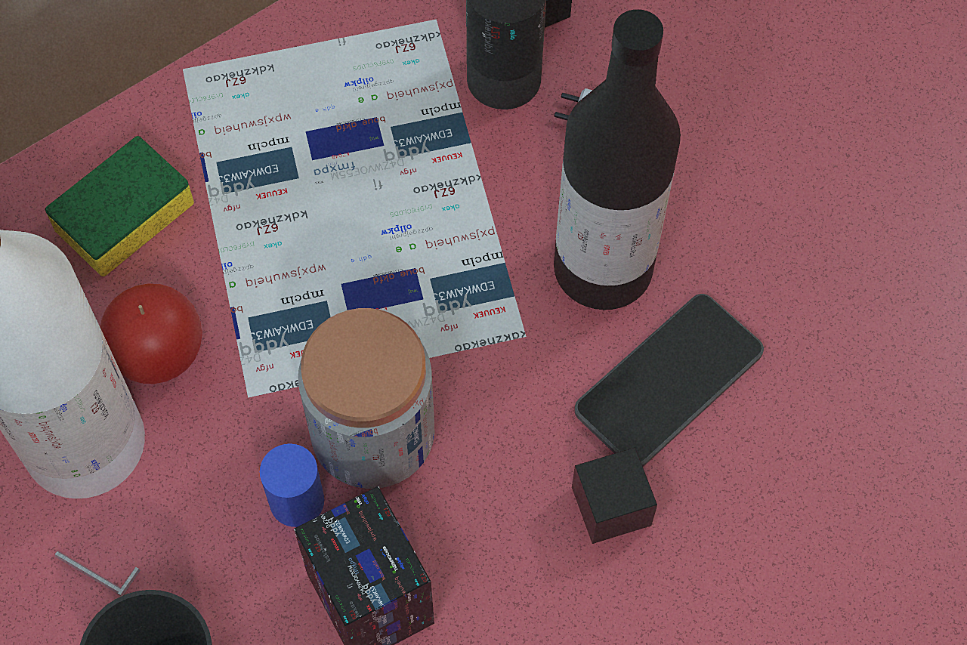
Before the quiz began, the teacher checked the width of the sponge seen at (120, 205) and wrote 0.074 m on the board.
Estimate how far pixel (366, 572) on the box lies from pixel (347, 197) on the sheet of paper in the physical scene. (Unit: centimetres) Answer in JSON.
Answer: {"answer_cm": 38.4}
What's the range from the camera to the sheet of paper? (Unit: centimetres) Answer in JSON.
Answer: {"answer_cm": 143.1}
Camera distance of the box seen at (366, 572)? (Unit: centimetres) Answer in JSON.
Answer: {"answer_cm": 117.2}
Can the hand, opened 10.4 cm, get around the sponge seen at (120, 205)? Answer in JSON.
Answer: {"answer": true}
